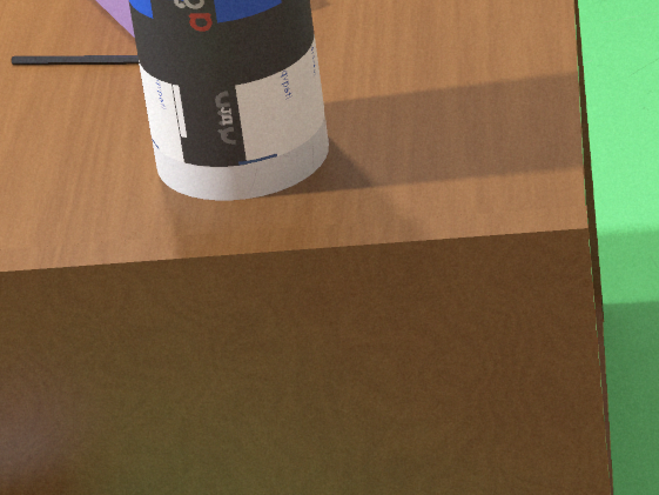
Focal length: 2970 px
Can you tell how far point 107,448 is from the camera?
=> It's about 1152 mm away.
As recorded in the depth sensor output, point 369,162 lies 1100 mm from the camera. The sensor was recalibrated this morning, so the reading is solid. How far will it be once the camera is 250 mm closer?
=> That comes to 850 mm.
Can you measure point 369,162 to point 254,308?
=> Straight line: 75 mm.
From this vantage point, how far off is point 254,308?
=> 1067 mm from the camera.
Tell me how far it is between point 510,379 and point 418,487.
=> I get 59 mm.
